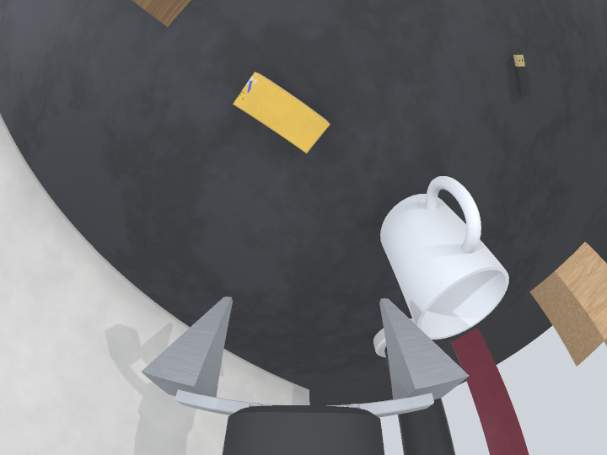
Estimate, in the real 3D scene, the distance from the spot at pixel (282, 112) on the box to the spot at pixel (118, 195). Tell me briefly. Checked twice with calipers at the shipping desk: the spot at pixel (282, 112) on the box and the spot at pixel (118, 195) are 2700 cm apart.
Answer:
2700 cm can't be right. It looks like about 20 cm.
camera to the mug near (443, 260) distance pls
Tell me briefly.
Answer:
Looks like 14 cm.
